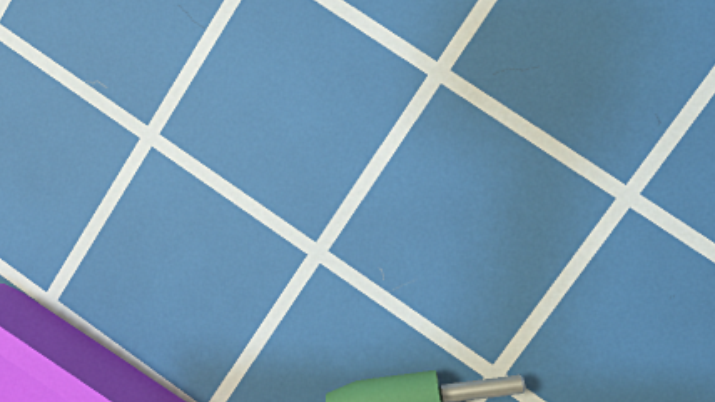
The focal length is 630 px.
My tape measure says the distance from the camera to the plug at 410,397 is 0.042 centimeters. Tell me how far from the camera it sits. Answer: That 0.042 centimeters doesn't fit this picture. I'd estimate 13 centimeters.
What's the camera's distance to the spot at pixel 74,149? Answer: 15 centimeters.
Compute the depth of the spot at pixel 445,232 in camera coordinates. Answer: 14 centimeters.
